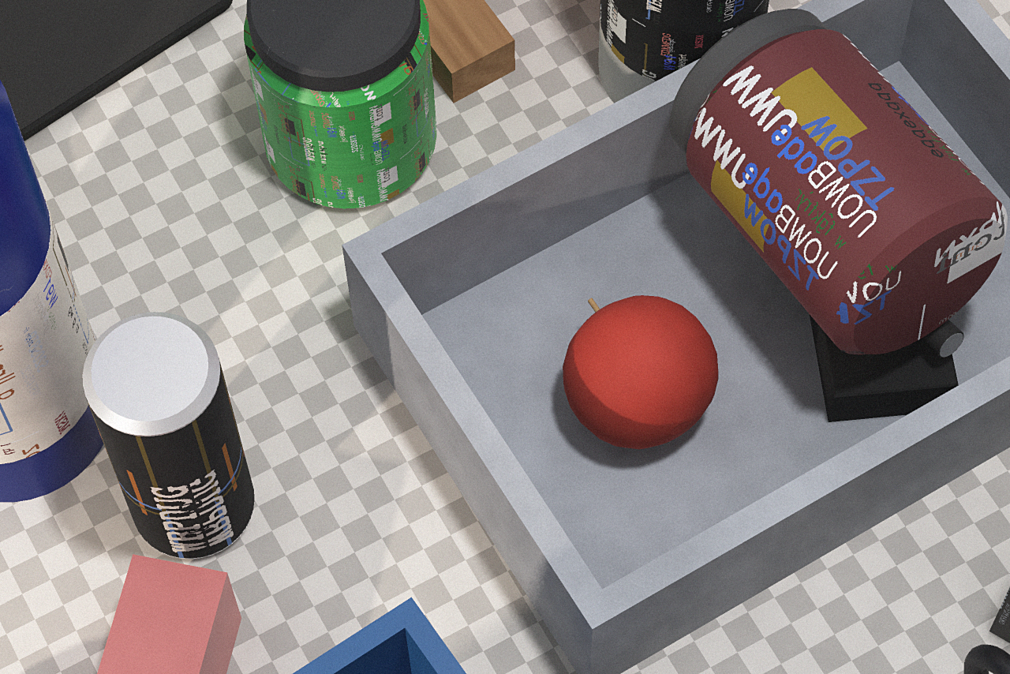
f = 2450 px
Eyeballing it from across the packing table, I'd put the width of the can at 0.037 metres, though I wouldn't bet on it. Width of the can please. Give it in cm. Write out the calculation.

Distance from the camera ≈ 96.5 cm
Endpoints: (107, 453), (234, 418)
Span in pixels = √((234 − 107)² + (453 − 418)²) = 132 px
Real span = distance from the camera × span in pixels ÷ focal length = 96.5 × 132 ÷ 2450 = 5.2 cm
